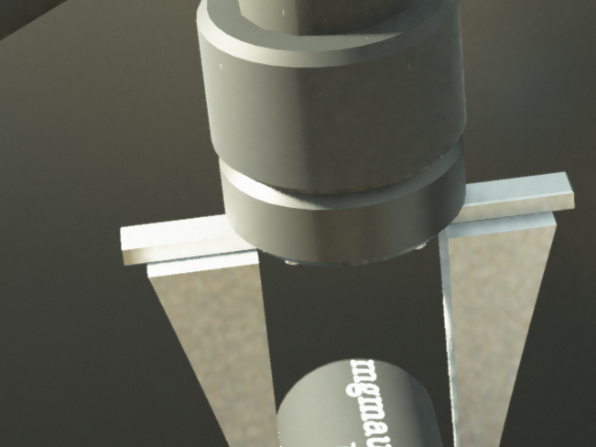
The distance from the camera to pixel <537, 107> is 90.9 cm.
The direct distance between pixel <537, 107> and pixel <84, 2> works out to 17.7 cm.
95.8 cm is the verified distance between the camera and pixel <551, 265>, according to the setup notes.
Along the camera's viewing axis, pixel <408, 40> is 64.9 cm out.
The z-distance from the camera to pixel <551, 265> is 95.8 cm.
